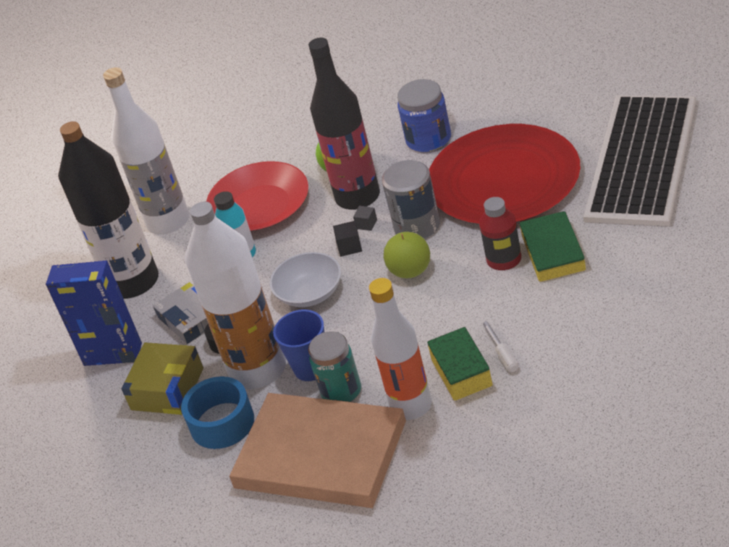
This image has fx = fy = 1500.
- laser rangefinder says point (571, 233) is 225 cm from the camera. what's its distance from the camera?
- 225 cm
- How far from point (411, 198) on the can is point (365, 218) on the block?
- 11 cm
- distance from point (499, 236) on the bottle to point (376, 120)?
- 47 cm
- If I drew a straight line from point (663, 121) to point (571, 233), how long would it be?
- 30 cm
